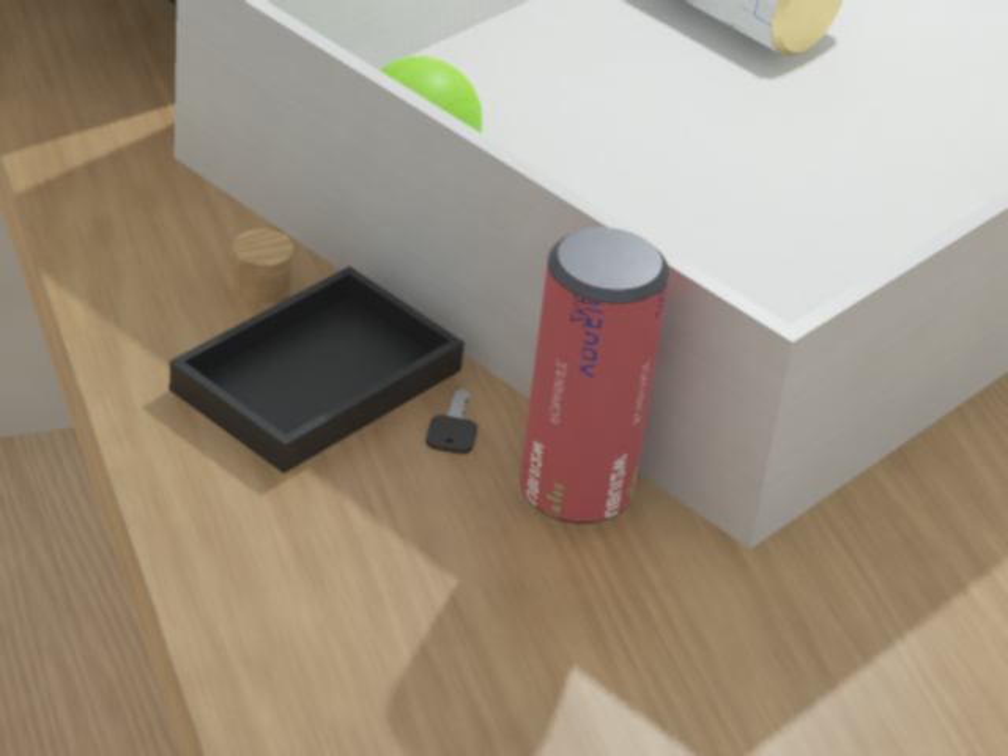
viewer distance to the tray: 127.7 centimeters
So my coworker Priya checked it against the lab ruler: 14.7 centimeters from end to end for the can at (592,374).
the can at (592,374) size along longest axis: 14.7 centimeters
